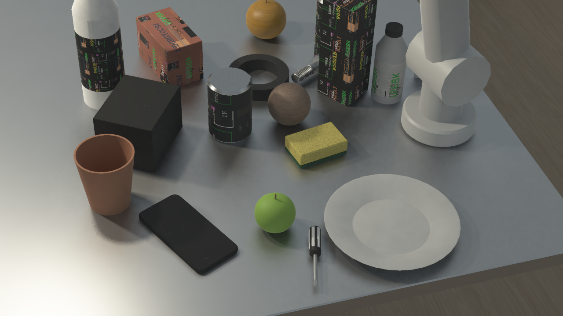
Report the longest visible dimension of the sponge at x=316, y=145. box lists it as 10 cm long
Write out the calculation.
Physical size ≈ 10.0 cm (as stated)
Answer: 10.0 cm
